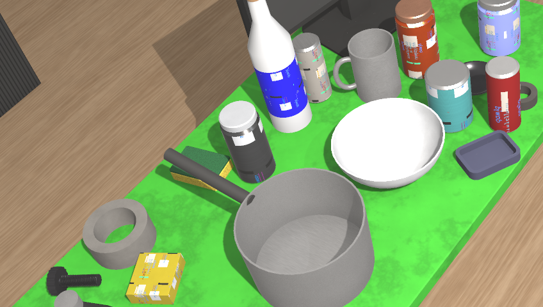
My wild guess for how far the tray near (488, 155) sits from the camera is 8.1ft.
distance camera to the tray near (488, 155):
4.6ft
